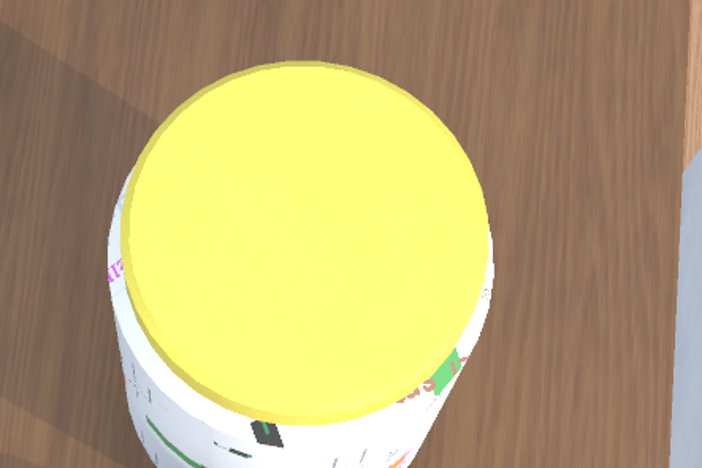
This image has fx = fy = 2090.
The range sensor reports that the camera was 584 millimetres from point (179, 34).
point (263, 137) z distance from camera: 433 millimetres
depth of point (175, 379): 434 millimetres
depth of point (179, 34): 584 millimetres
